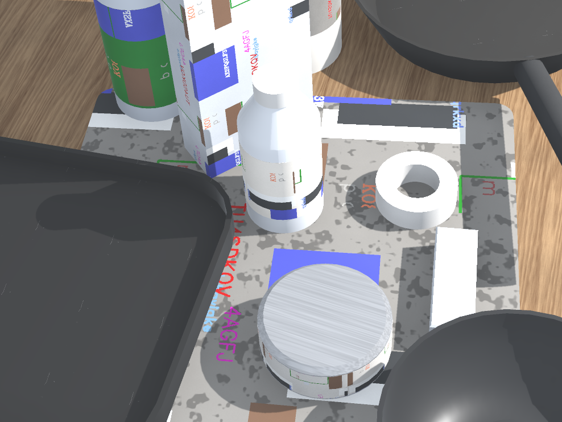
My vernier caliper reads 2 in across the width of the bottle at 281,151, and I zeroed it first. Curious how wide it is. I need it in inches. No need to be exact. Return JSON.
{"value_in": 2}

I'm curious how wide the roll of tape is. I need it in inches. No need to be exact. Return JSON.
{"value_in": 2}

